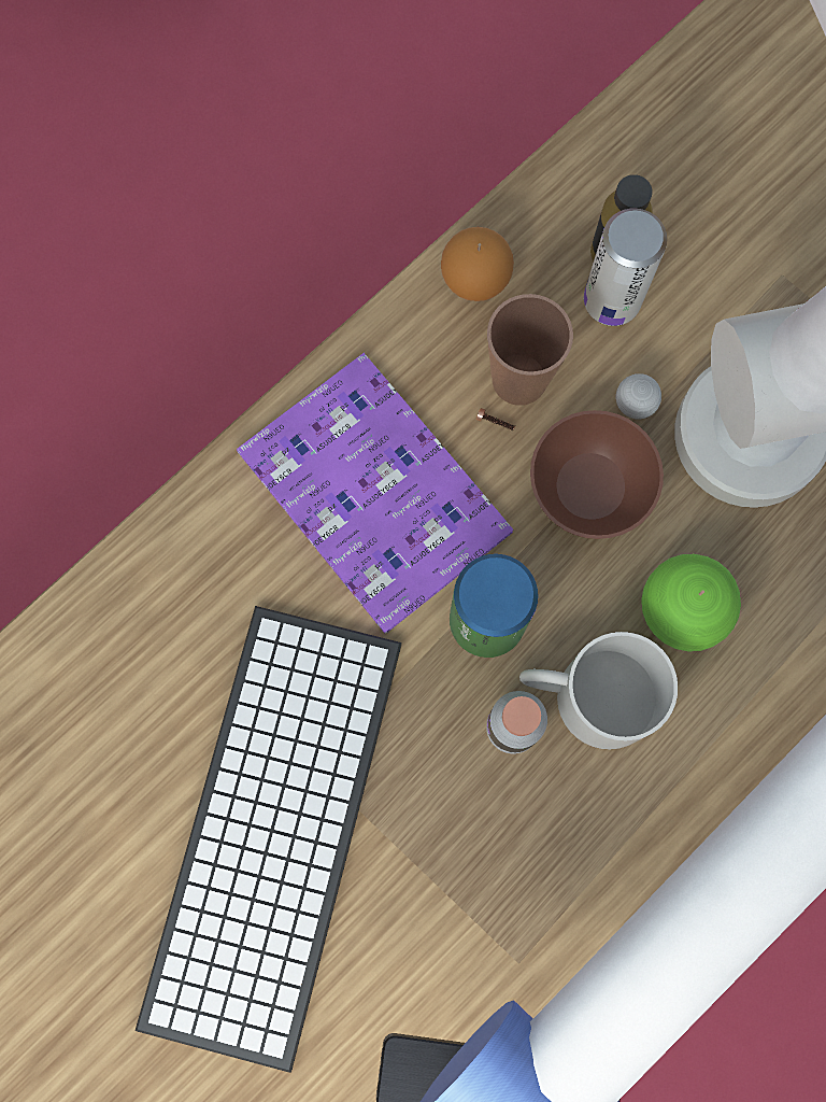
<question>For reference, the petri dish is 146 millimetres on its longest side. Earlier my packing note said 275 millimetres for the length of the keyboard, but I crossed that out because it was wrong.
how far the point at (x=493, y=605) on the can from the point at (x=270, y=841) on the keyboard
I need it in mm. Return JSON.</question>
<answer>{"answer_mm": 275}</answer>
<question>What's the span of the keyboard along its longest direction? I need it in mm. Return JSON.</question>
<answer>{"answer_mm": 357}</answer>
